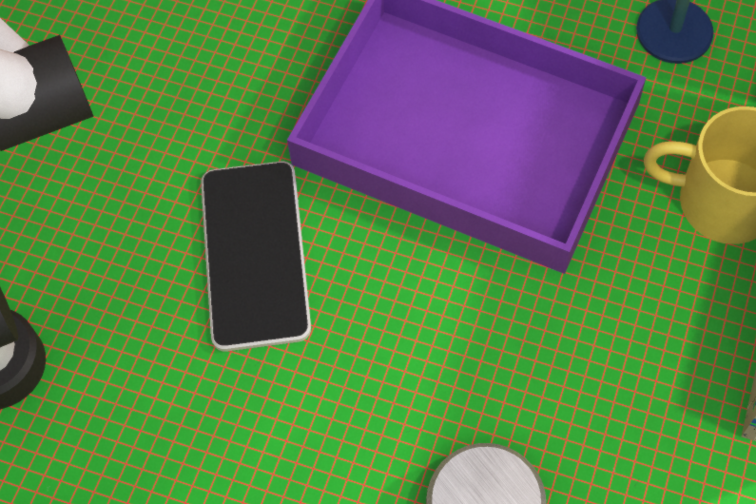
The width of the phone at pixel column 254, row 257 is 8 centimetres.
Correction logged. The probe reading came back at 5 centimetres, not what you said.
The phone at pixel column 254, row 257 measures 5 centimetres across.
